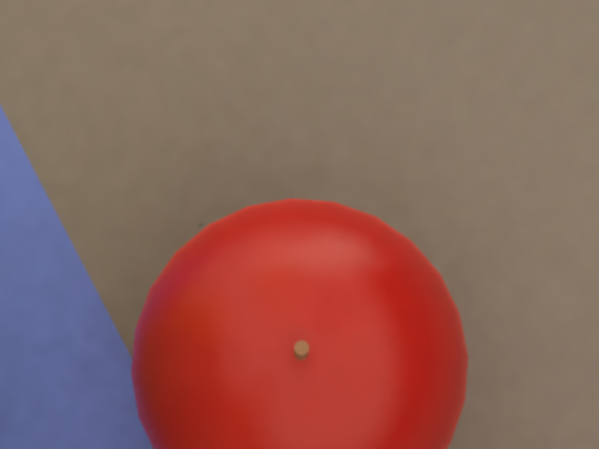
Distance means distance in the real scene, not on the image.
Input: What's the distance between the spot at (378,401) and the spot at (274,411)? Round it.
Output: Approx. 2 centimeters.
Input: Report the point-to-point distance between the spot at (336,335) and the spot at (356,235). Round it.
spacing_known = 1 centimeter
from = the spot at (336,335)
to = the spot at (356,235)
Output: 1 centimeter.
